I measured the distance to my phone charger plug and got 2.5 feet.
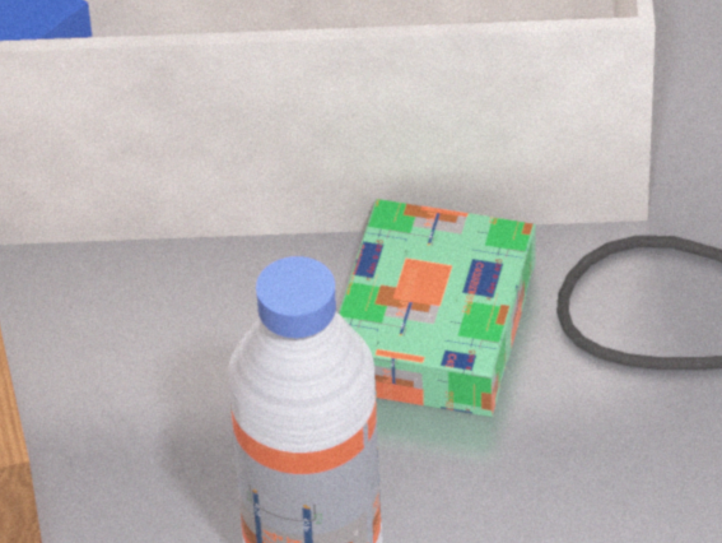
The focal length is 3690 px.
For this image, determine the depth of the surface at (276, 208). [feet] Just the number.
5.3
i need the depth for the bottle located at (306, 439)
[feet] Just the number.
4.7
